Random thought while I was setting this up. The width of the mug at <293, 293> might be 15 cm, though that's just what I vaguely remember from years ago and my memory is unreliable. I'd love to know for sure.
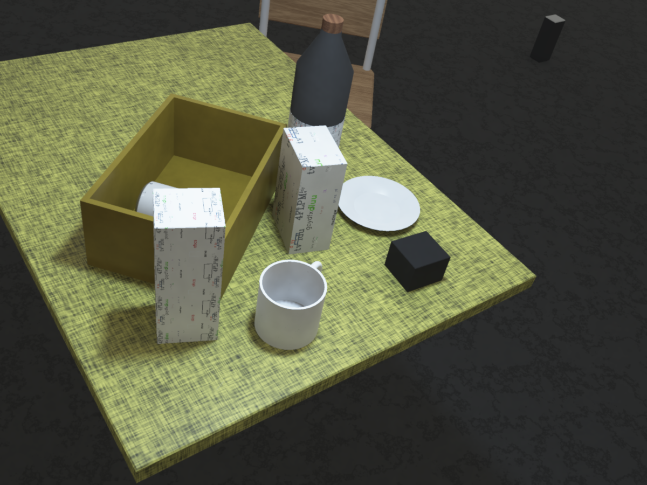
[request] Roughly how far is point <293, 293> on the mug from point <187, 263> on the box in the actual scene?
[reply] 20.9 cm
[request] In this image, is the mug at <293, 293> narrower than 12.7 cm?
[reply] yep
